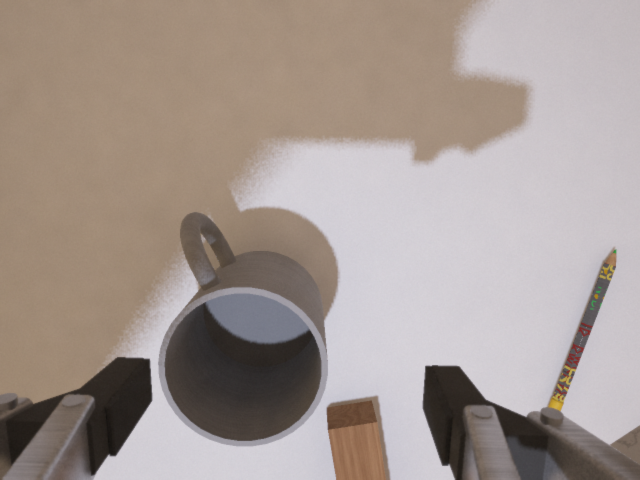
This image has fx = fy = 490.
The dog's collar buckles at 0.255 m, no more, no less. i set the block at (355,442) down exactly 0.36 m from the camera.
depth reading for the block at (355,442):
0.36 m.
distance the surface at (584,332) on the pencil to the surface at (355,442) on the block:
0.195 m.
